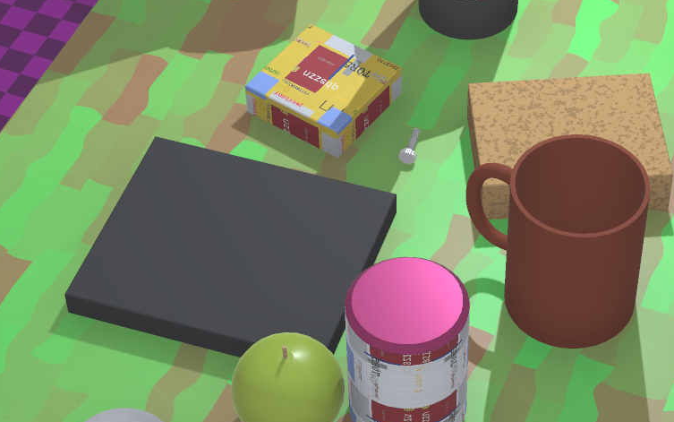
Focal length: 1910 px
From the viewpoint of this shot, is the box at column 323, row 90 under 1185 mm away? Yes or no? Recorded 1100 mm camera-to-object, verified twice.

yes

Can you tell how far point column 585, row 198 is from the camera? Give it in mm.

1009 mm

